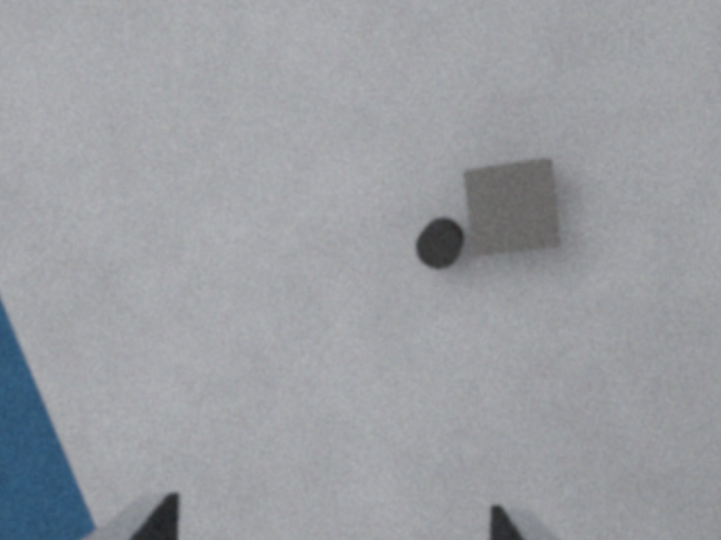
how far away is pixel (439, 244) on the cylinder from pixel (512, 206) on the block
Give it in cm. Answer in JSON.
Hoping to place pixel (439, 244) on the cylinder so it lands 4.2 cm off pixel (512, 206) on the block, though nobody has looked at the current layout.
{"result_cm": 4.7}
